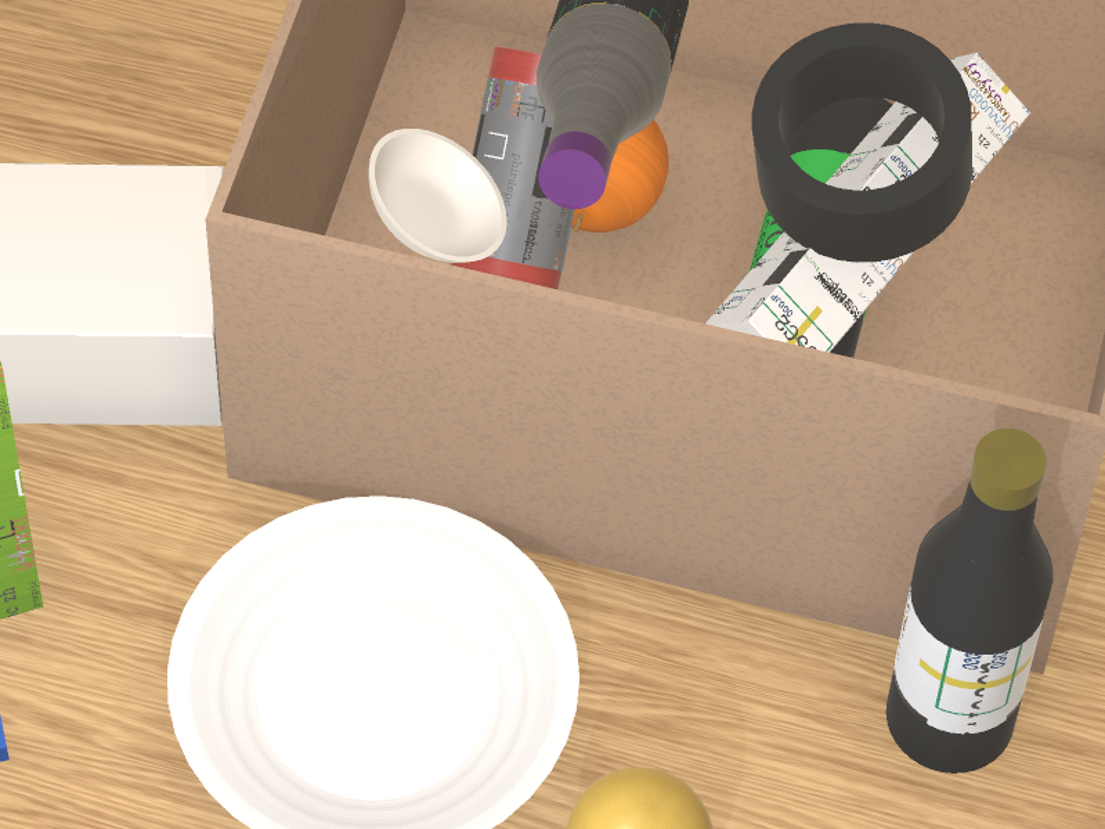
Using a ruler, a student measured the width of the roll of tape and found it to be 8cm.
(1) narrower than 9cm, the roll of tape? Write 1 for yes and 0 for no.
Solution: 1
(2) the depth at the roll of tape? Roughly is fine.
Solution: 148cm
